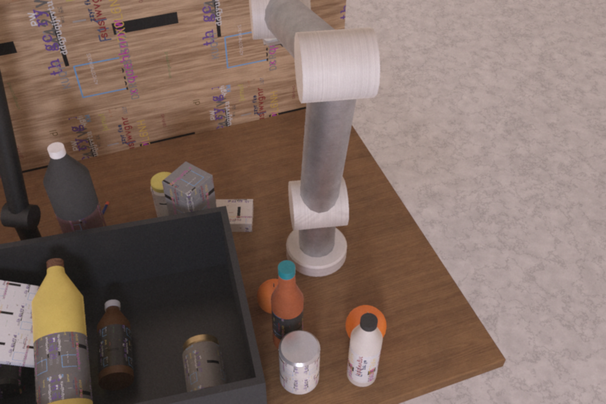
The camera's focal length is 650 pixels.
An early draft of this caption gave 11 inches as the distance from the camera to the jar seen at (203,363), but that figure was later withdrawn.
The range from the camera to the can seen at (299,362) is 45 inches.
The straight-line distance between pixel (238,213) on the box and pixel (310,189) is 13 inches.
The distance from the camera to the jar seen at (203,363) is 46 inches.
